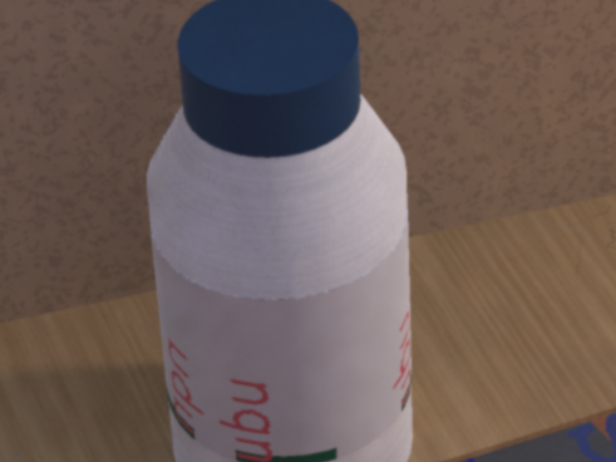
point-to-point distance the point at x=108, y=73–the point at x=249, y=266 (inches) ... 2.8
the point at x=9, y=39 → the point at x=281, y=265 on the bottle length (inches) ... 3.1
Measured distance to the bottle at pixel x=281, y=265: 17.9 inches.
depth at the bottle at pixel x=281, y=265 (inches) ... 17.9
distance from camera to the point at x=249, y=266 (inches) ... 17.9
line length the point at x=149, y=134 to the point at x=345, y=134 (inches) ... 3
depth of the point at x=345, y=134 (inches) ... 17.9
